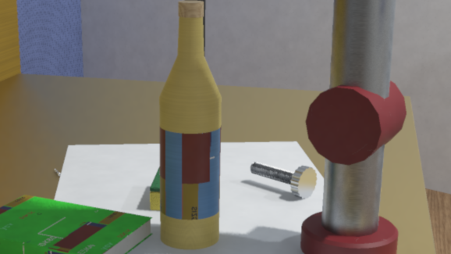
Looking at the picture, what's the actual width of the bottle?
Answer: Approximately 2.9 in
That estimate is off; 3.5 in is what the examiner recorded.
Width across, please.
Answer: 3.5 in
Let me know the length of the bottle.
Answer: Approximately 14.4 in
